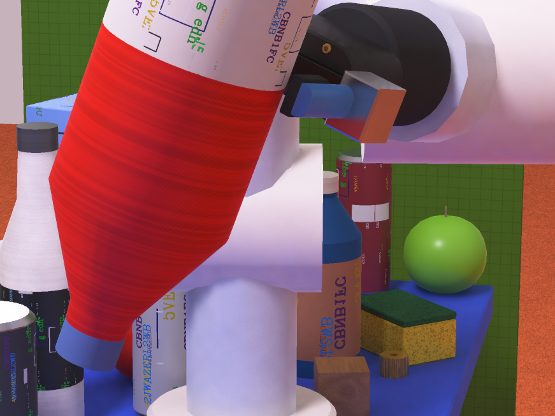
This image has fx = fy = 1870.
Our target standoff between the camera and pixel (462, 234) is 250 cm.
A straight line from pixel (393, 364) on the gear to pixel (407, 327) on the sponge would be 4 cm long.
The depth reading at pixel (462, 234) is 174 cm.
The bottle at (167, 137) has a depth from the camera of 81.1 cm.
